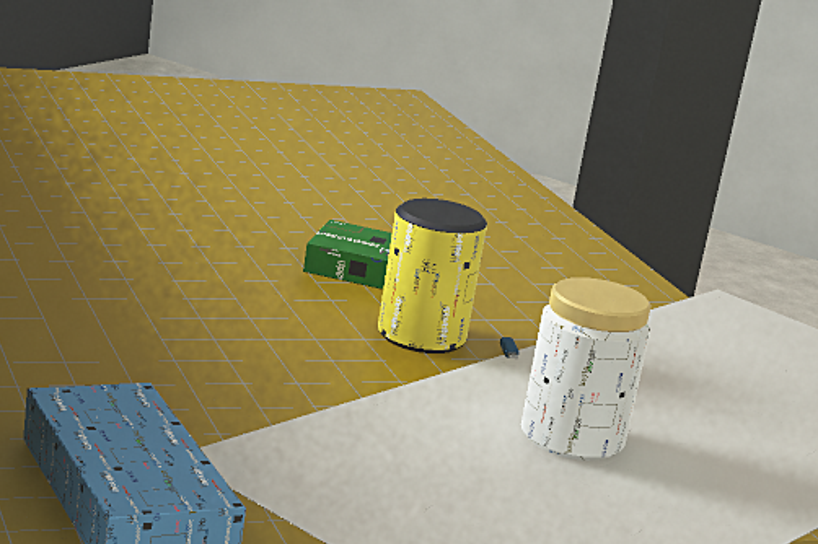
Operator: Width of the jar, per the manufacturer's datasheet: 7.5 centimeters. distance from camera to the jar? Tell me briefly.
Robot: The jar has a depth from the camera of 129.4 centimeters.
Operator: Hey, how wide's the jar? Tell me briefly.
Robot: Measured across, the jar comes to 7.5 centimeters.
